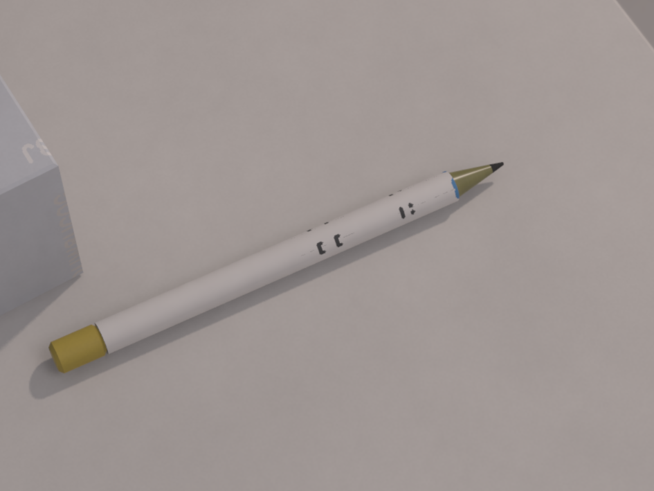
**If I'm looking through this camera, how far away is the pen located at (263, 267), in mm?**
roughly 425 mm

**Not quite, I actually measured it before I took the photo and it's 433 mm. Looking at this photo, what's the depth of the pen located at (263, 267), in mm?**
433 mm

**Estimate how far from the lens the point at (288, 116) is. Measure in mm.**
roughly 467 mm

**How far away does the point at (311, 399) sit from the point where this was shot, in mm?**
roughly 424 mm

